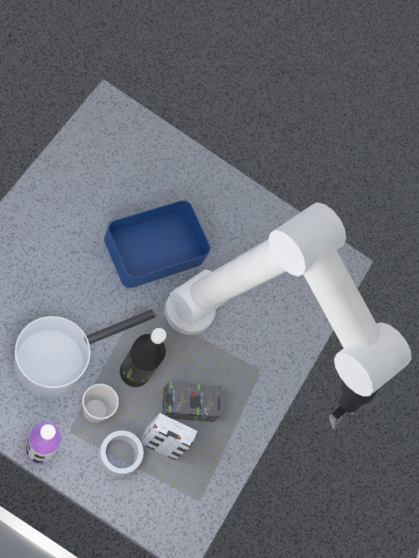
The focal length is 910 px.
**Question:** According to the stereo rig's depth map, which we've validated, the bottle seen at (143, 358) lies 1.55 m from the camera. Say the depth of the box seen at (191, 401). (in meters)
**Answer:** 1.66 m

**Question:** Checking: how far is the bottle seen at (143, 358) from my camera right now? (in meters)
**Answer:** 1.55 m

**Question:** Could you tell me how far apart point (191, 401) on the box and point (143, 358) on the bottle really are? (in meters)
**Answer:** 0.16 m

